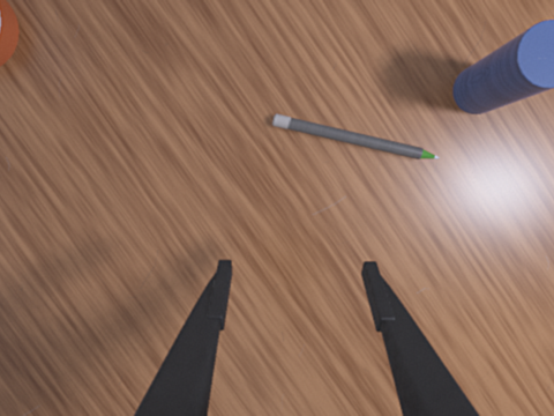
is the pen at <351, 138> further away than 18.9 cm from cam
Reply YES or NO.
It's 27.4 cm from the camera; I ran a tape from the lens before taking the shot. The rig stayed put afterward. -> YES
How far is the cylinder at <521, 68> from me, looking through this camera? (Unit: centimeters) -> The camera is 20.1 cm from the cylinder at <521, 68>.
